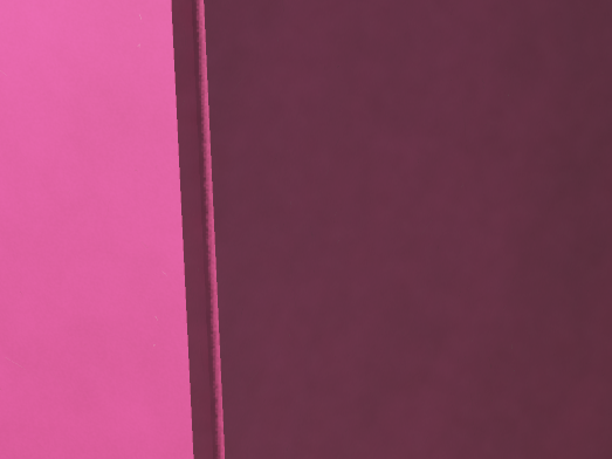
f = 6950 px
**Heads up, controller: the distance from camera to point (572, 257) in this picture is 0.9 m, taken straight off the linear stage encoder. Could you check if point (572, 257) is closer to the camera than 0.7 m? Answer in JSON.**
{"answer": false}

